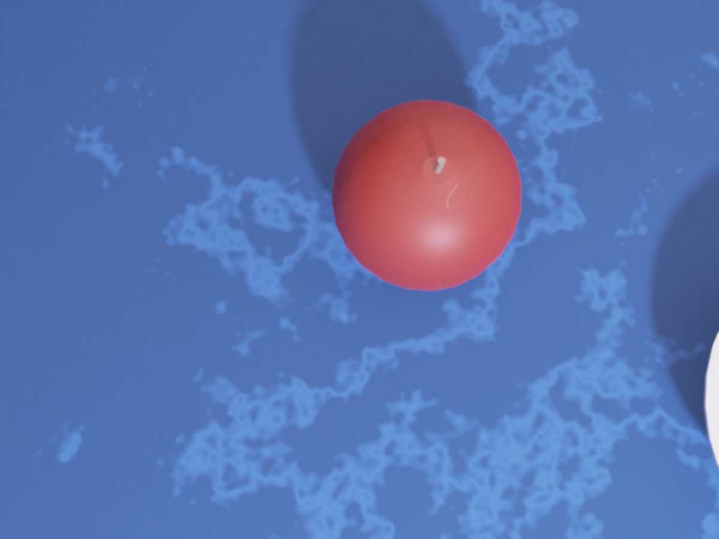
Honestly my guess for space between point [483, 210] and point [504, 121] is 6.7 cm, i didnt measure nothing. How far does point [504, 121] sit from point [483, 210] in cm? 8.8 centimetres
